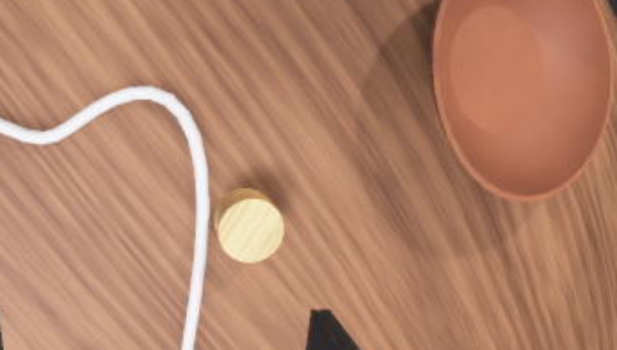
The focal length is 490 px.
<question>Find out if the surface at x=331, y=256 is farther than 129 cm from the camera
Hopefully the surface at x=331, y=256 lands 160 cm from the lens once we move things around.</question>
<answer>no</answer>
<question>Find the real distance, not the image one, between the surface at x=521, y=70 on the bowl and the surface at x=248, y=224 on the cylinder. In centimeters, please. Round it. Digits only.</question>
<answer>18</answer>
